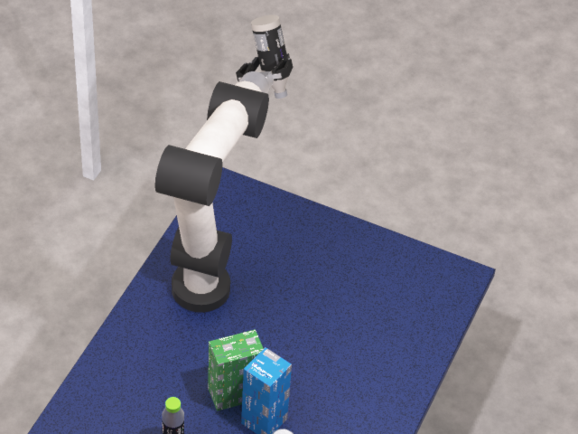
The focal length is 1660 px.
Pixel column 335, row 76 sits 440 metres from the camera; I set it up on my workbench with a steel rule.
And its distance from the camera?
I think there's been a mix-up: it looks like 5.06 metres, not 440 metres.
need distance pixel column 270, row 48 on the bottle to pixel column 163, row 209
Around 0.99 metres
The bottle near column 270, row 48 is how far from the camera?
Around 3.8 metres
